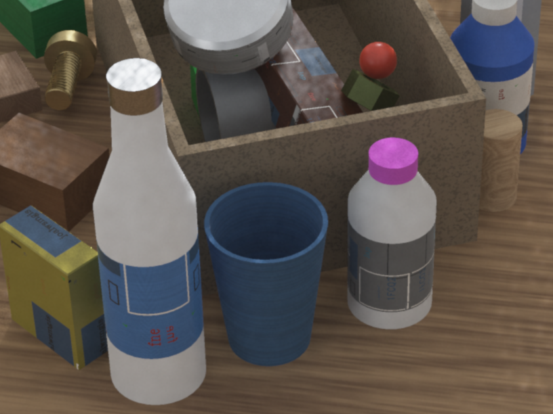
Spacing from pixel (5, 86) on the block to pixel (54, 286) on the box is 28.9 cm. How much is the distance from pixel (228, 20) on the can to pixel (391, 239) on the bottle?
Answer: Approximately 21.7 cm.
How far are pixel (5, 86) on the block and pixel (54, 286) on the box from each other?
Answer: 28.9 cm.
